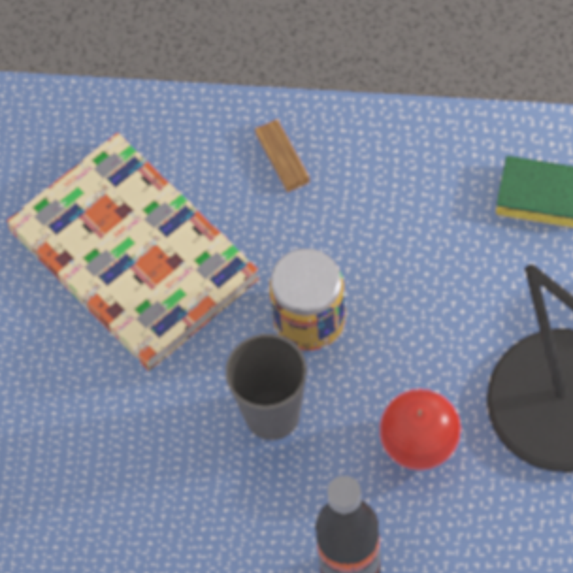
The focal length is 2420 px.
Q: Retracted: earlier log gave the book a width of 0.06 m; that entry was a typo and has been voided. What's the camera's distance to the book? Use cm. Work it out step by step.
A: Physical size ≈ 15.4 cm
Opposite edges: (81, 300), (184, 198)
Size in pixels = sqrt((184 - 81)^2 + (300 - 198)^2) = 145 px
Distance = focal length * physical size / size in pixels = 2420 * 15.4 / 145 = 257.0 cm
